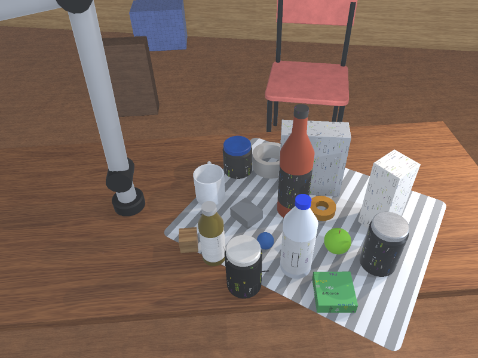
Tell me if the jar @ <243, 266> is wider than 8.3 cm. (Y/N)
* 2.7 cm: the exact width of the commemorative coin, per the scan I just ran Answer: N
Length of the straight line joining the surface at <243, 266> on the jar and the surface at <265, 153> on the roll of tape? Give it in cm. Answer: 46.9 cm
